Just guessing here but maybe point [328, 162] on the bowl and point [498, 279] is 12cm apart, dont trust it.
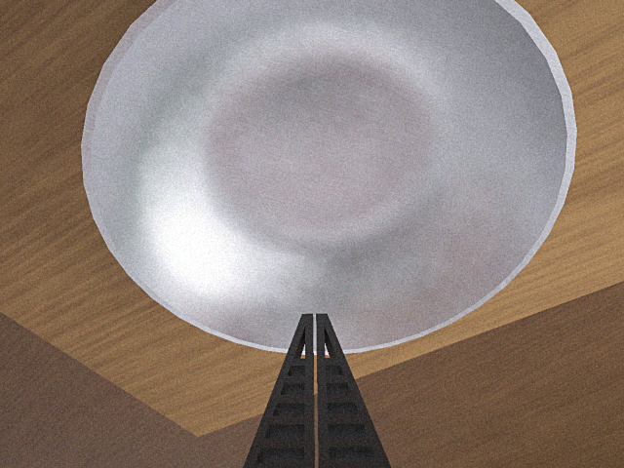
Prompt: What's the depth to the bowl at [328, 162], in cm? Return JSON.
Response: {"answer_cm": 20.4}

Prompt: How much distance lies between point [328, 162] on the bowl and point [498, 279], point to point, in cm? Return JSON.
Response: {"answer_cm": 8.8}

